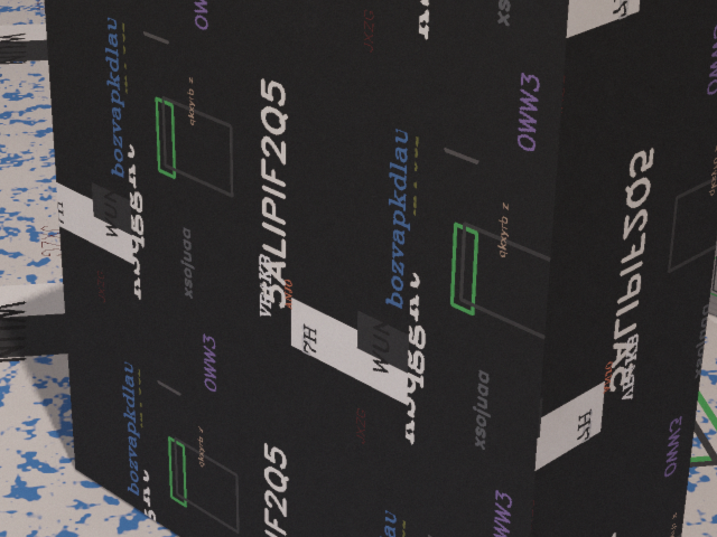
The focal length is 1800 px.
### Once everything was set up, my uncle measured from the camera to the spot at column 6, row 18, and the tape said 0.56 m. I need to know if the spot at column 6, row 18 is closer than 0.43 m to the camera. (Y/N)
N

